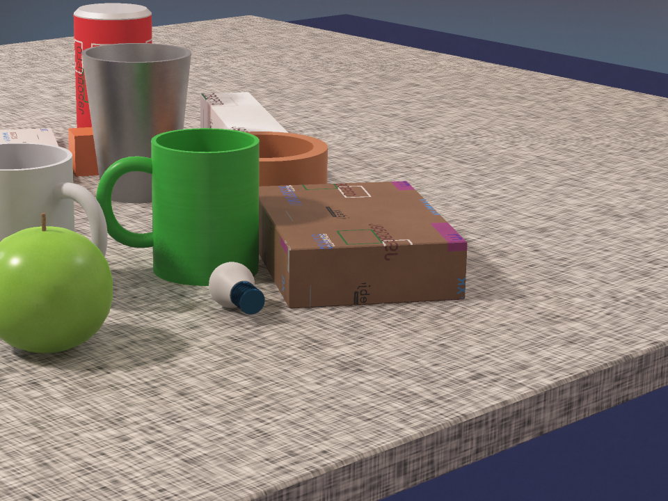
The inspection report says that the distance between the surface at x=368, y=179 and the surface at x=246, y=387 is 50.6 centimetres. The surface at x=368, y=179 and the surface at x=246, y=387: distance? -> 50.6 centimetres.
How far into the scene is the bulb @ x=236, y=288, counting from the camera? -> About 108.8 centimetres.
